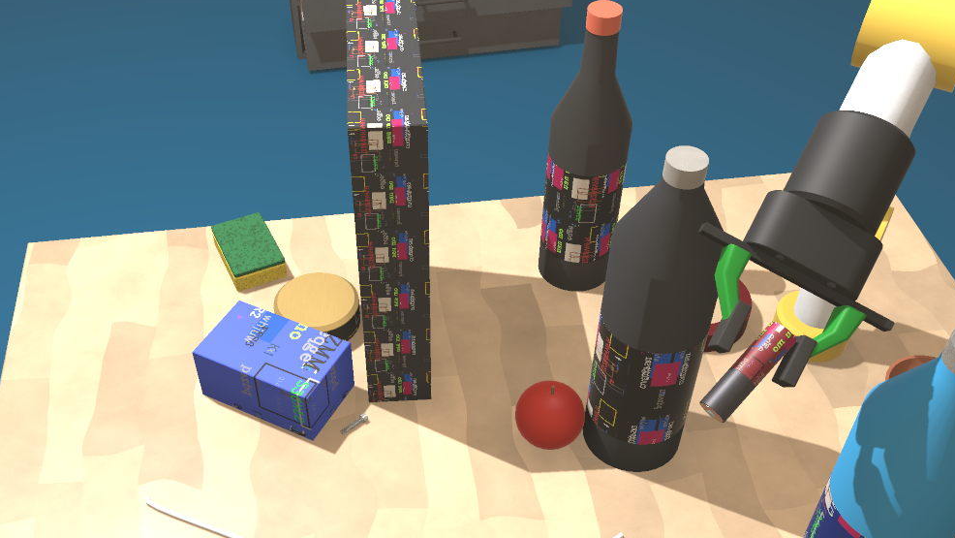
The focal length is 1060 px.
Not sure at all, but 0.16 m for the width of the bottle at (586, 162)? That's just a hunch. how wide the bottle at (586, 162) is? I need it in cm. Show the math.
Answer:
Depth ≈ 98.9 cm
Endpoints: (549, 140), (628, 150)
Span in pixels = √((628 - 549)² + (150 - 140)²) = 80 px
Physical span = depth · span in pixels / focal length = 98.9 · 80 / 1060 = 7.5 cm
